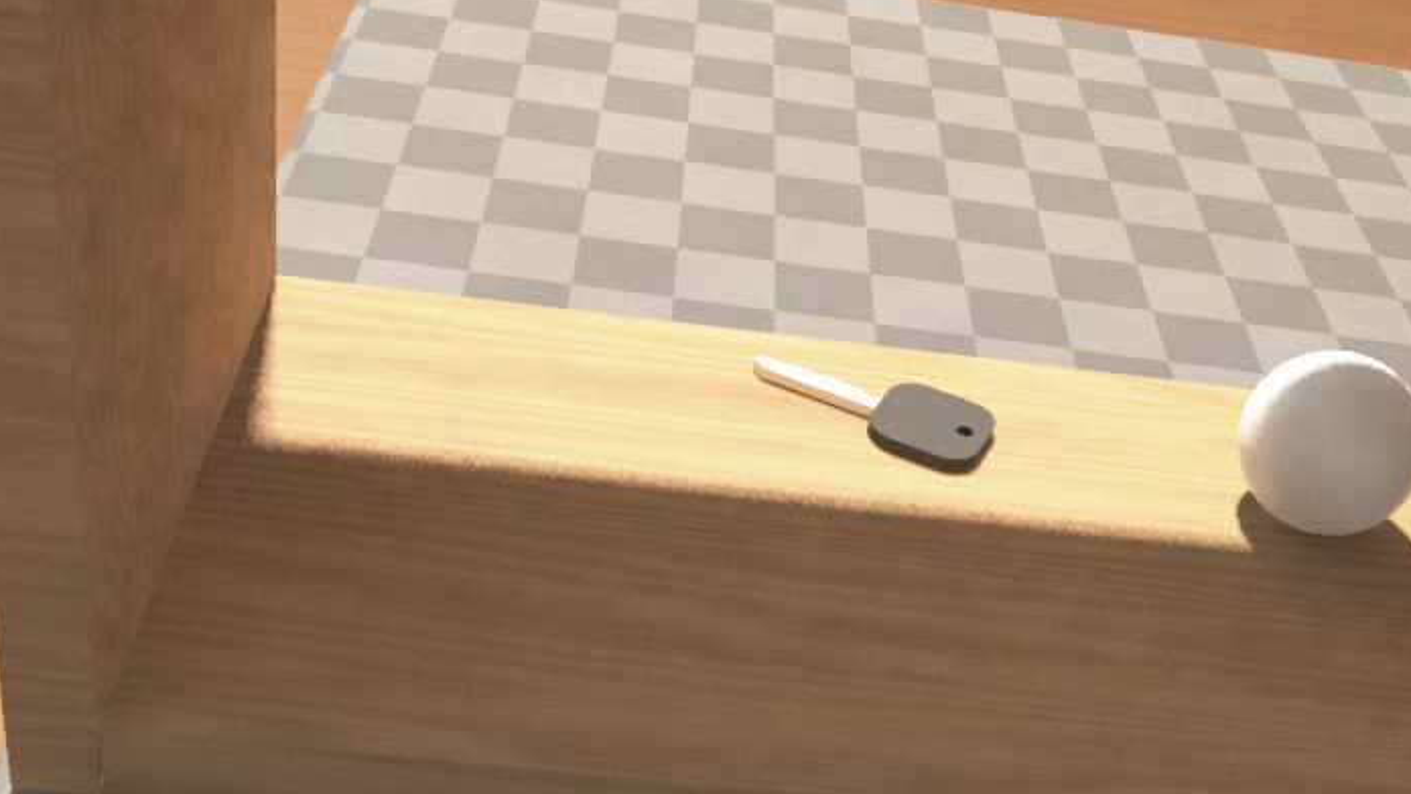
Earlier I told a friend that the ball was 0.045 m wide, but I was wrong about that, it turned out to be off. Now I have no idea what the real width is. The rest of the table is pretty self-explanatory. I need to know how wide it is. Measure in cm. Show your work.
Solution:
Distance from the camera ≈ 40.9 cm
Opposite edges: (1266, 509), (1398, 377)
Apparent size = √((1398 - 1266)² + (509 - 377)²) = 187 px
Focal length ≈ 1880 px
True size = distance from the camera × apparent size / focal length = 40.9 × 187 / 1880 = 4.1 cm
